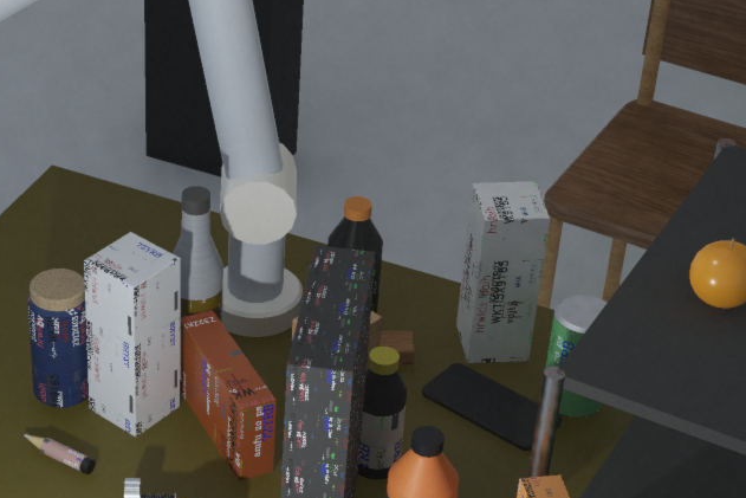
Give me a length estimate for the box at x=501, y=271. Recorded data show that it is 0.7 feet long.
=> According to the information above, 0.7 feet.
